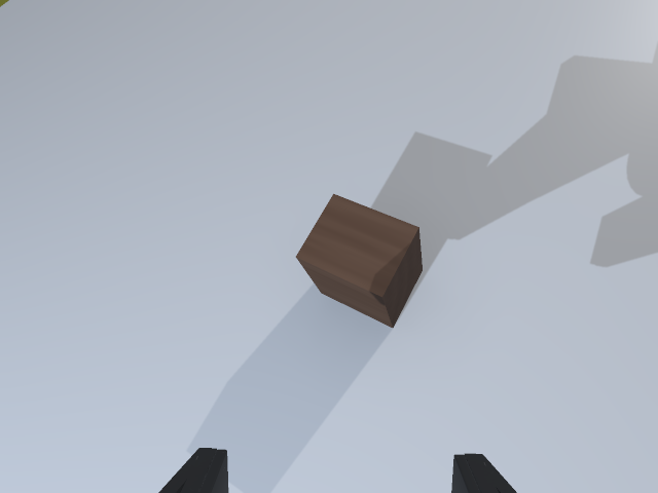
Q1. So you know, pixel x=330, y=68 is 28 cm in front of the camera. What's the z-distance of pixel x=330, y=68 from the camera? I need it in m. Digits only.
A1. 0.28

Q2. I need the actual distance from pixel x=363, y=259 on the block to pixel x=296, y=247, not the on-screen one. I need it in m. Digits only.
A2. 0.066

